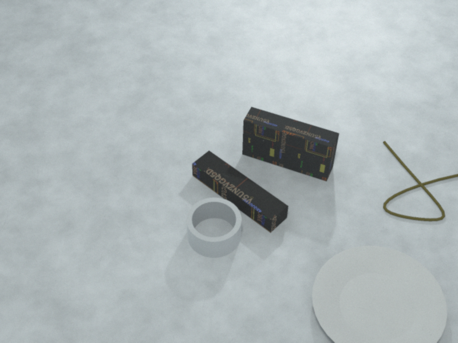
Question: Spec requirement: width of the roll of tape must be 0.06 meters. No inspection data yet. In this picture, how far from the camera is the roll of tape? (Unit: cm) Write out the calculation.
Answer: True size ≈ 9.1 cm
Opposite edges: (186, 227), (240, 227)
Size in pixels = 240 − 186 = 54 px
Focal length ≈ 700 px
Depth = focal length × true size / size in pixels = 700 × 9.1 / 54 = 118.0 cm
